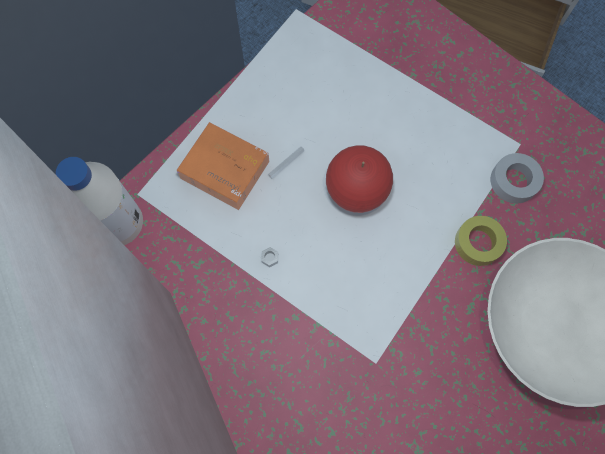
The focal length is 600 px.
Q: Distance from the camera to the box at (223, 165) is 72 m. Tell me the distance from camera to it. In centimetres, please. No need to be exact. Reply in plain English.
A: It looks closer to 72 centimeters, so I'd double-check that 72 m.
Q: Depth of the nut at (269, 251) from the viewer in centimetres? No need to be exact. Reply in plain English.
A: Roughly 70 centimeters from the viewpoint.
